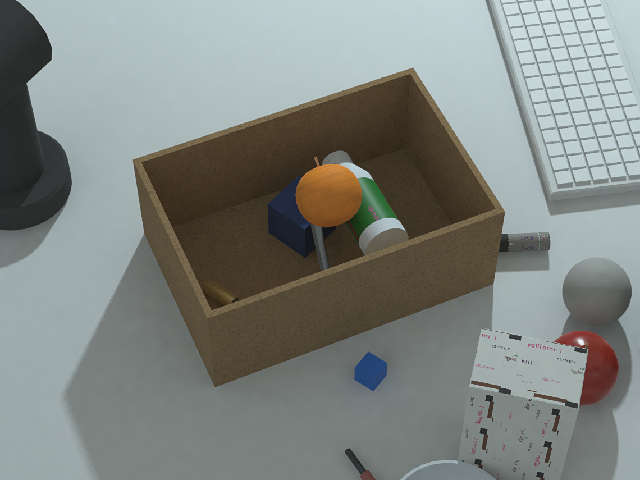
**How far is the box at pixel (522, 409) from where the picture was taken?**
1.29 m

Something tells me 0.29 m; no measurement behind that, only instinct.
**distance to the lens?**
1.29 m

